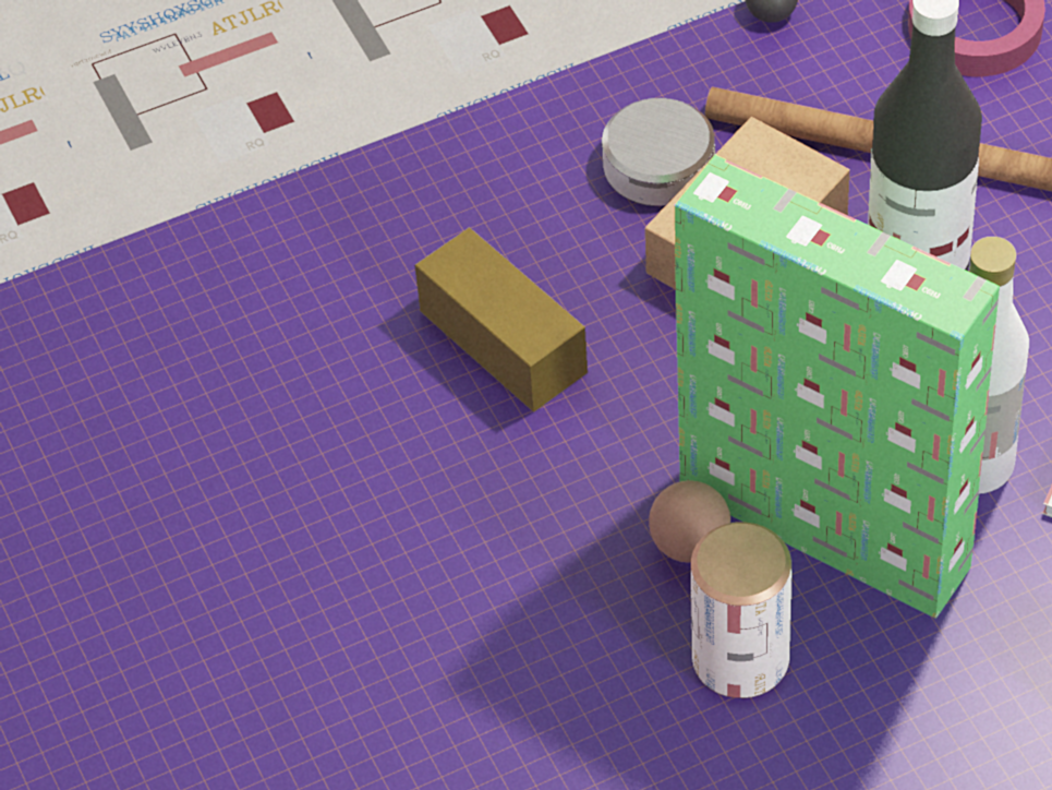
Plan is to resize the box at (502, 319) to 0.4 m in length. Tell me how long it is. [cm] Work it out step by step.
Depth: about 241.8 cm
Opposite edges: (430, 254), (573, 382)
Apparent size = sqrt((573 - 430)^2 + (382 - 254)^2) = 192 px
Focal length: about 3340 px
Actual size = depth * apparent size / focal length = 241.8 * 192 / 3340 = 13.9 cm
